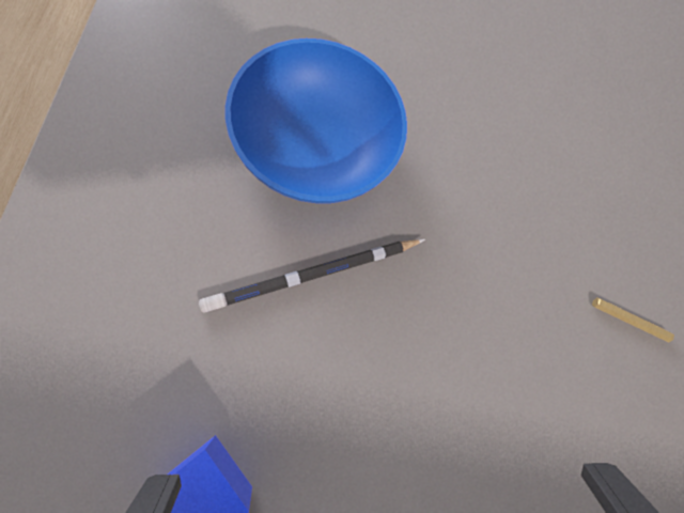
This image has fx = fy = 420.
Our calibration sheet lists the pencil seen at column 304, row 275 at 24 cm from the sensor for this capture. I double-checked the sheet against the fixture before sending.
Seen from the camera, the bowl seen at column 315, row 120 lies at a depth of 27 cm.
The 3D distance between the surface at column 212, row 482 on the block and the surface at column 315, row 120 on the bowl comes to 21.1 cm.
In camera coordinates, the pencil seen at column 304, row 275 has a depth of 24 cm.
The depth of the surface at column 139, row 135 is 25.2 cm.
